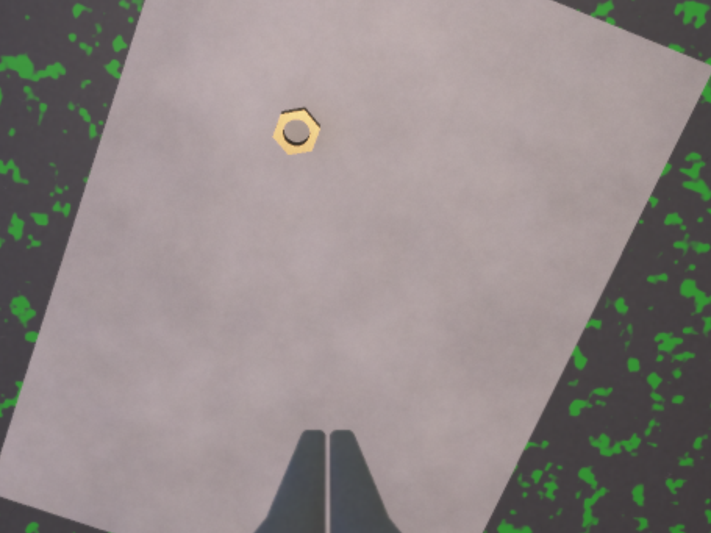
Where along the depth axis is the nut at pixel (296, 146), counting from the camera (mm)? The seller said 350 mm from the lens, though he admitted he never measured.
431 mm
